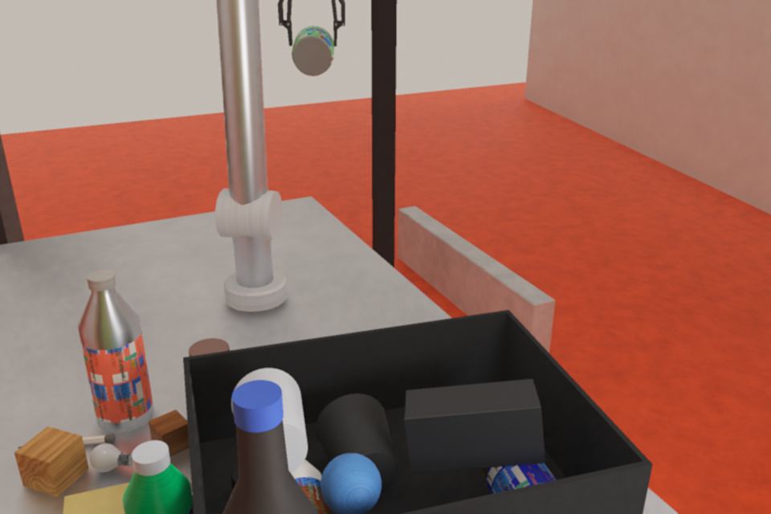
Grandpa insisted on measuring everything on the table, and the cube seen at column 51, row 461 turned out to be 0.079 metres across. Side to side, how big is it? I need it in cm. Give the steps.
True size = 7.9 cm (your figure)
No estimate is needed, so the answer is 7.9 cm.
